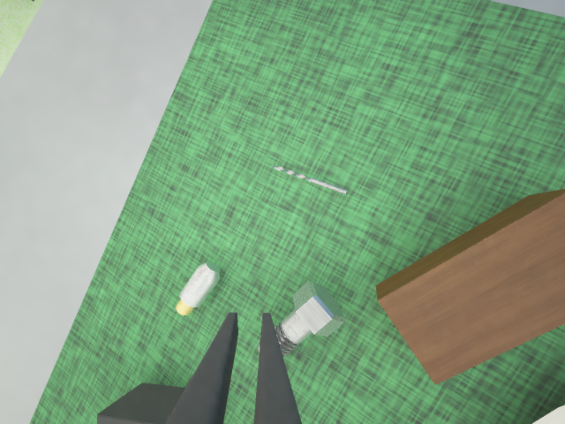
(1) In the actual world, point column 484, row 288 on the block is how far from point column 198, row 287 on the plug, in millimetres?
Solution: ~187 mm
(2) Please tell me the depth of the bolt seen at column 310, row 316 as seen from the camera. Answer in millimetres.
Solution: ~177 mm
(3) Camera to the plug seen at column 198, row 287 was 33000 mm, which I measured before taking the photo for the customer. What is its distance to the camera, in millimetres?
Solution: 33000 mm can't be right. It looks like about 215 mm.
